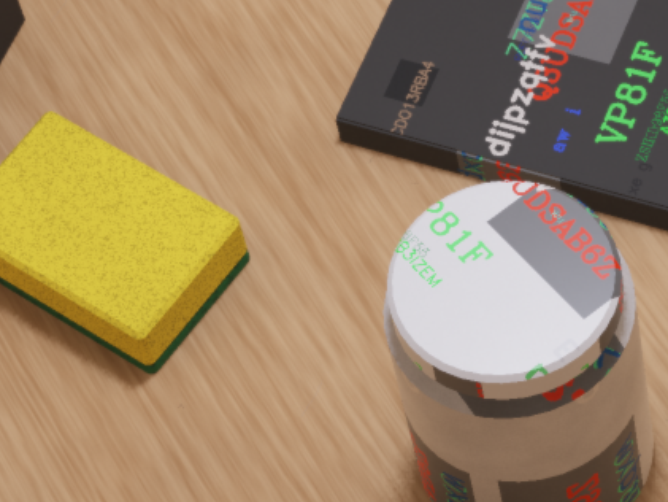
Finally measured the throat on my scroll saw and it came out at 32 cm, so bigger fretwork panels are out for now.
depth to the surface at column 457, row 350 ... 118 cm
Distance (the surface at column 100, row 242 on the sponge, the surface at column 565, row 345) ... 23 cm
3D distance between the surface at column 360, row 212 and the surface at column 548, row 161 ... 8 cm
